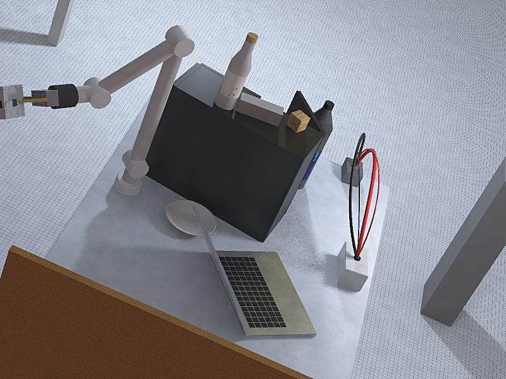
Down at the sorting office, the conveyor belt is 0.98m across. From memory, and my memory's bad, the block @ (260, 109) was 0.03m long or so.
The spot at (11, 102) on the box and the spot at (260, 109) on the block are 0.7m apart.
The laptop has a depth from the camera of 2.91m.
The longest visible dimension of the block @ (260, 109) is 0.13m.
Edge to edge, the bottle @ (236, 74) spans 0.06m.
